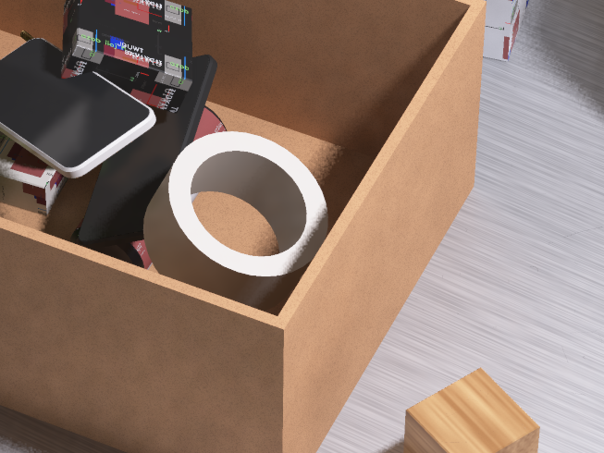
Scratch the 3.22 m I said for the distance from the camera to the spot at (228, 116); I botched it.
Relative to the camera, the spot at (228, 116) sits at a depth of 2.47 m.
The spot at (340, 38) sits 2.38 m from the camera.
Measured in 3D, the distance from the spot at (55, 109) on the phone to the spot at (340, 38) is 0.21 m.
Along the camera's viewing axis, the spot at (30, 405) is 2.29 m out.
